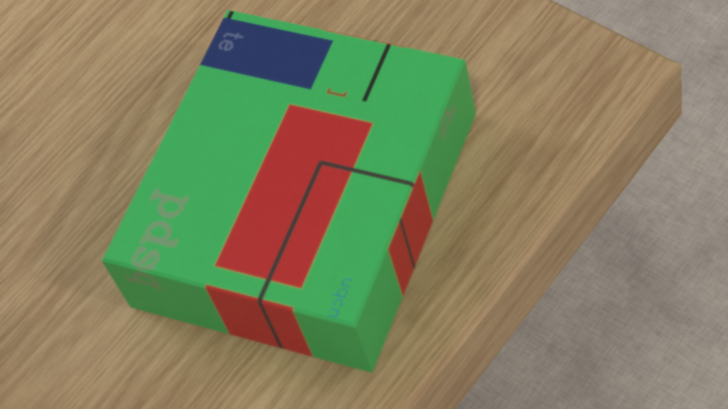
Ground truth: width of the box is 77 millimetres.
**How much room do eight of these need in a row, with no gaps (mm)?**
616 millimetres

